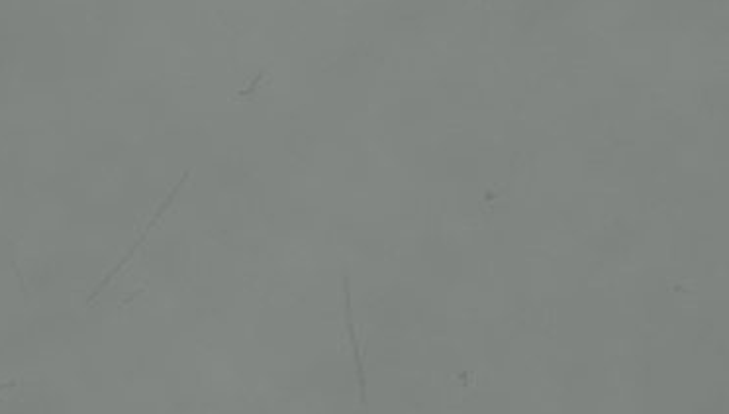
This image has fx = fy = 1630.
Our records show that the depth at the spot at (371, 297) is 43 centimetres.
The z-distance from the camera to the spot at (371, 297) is 43 centimetres.
